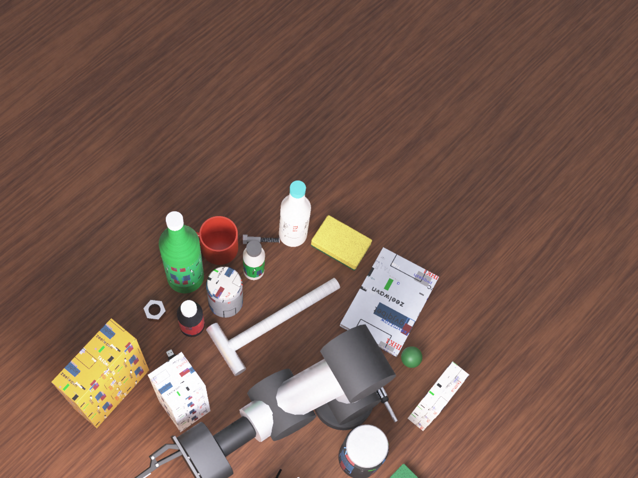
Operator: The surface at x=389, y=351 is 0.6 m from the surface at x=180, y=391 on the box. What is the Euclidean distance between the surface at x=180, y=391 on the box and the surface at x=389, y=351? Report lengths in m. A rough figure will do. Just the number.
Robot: 0.6
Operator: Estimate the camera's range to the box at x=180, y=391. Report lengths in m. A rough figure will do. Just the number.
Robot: 2.1
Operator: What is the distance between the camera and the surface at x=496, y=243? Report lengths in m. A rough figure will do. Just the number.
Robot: 2.6
